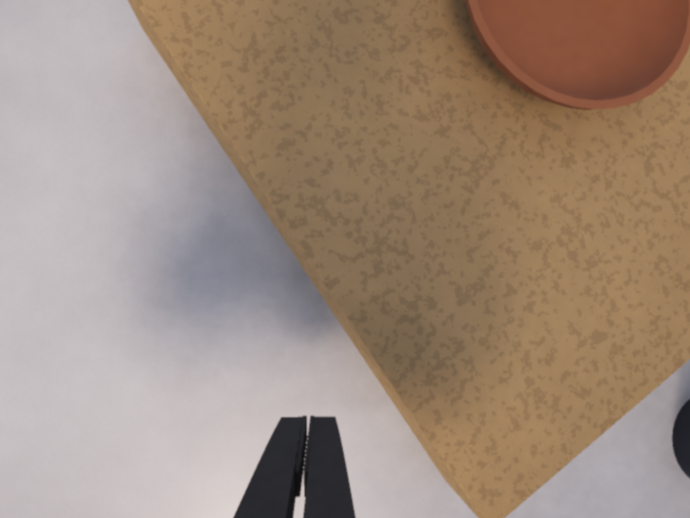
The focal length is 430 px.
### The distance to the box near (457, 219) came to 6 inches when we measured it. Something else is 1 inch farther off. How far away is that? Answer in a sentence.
That comes to 7 inches.

